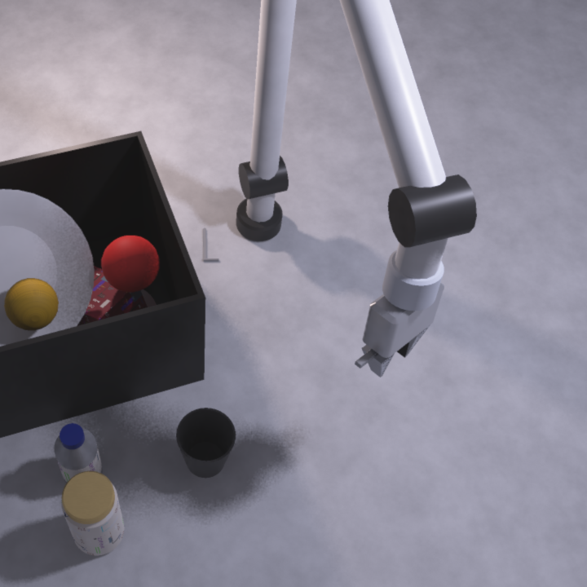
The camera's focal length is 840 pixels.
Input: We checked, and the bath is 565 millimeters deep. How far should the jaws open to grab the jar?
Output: Approximately 64 millimeters
